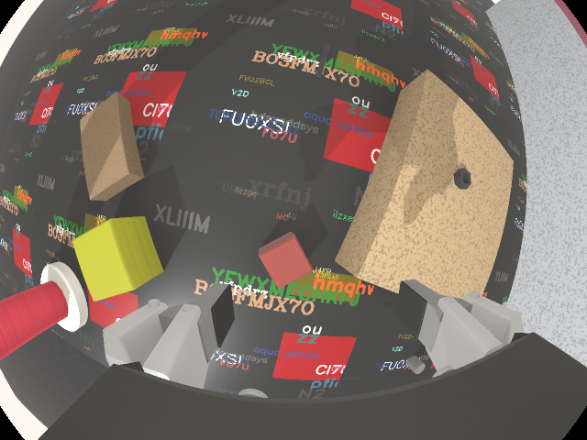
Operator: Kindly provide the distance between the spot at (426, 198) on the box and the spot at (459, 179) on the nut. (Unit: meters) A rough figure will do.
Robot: 0.04
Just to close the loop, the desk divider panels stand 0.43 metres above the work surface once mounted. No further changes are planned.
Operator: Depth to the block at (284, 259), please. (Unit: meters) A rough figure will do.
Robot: 0.16
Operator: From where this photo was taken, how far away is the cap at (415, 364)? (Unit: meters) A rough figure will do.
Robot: 0.2
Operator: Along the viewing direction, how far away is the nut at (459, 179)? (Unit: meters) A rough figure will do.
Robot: 0.14
